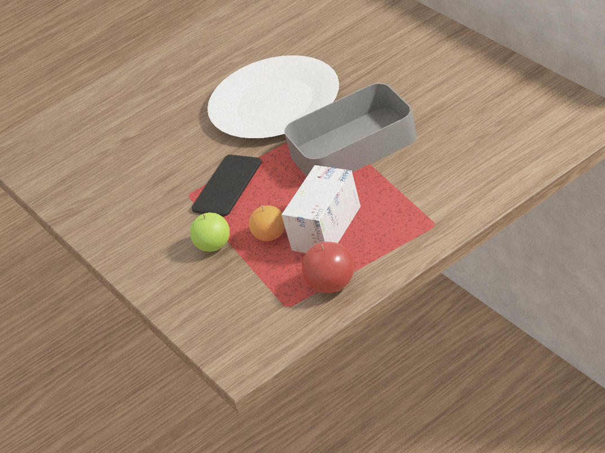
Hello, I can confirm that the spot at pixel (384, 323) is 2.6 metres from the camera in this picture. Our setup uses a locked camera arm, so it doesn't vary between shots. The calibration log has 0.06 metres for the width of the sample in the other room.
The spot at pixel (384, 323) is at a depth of 2.6 metres.
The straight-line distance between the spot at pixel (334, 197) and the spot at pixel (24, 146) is 0.54 metres.
